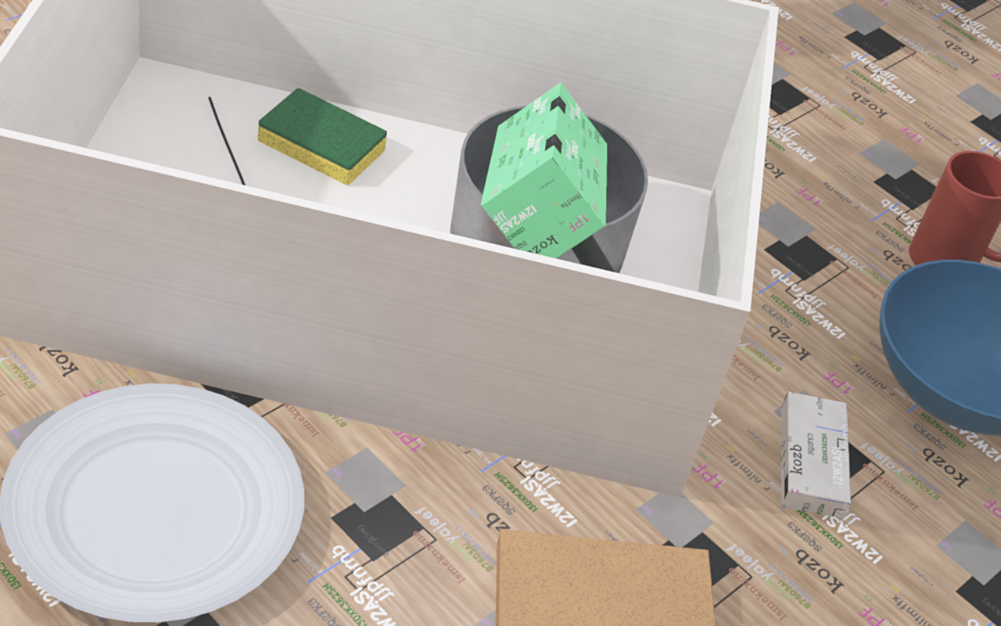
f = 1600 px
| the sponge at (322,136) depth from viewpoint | 1.5 m |
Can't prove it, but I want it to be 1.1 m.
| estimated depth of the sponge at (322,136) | 1.5 m |
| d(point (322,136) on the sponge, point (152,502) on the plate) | 0.4 m |
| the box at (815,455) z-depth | 1.3 m |
